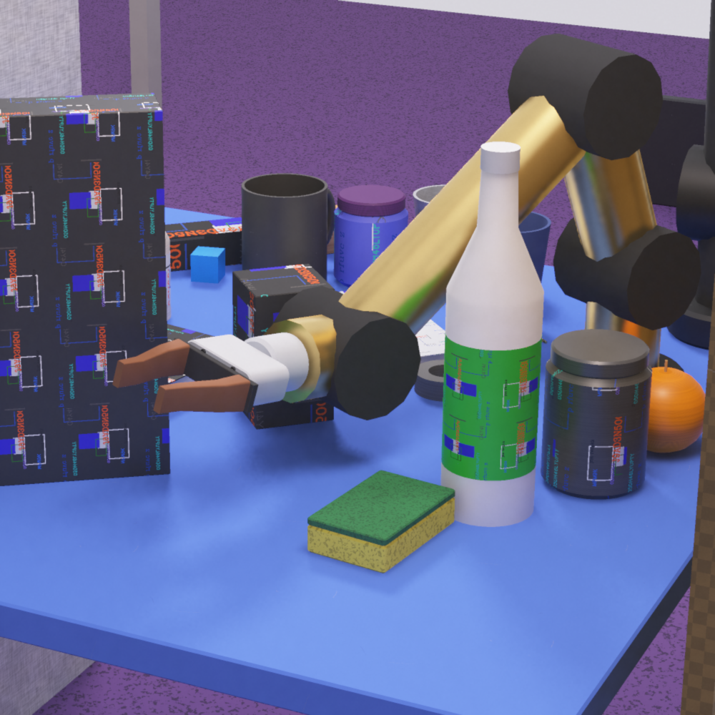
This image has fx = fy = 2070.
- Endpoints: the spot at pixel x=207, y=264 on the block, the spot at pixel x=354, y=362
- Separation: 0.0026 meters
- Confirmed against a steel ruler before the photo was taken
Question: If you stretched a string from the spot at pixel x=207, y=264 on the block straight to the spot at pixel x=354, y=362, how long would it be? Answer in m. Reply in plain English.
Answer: That 0.0026 meters doesn't fit this picture. I'd estimate 0.52 meters.

